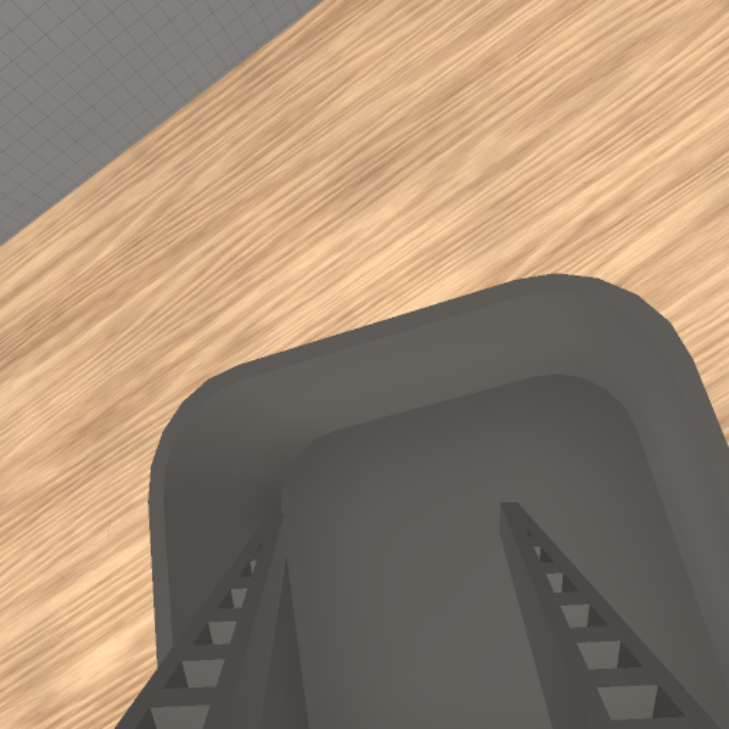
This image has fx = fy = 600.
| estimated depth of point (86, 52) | 50 cm. |
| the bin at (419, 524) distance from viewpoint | 22 cm. |
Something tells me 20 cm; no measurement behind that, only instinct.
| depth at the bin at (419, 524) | 22 cm. |
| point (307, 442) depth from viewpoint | 24 cm. |
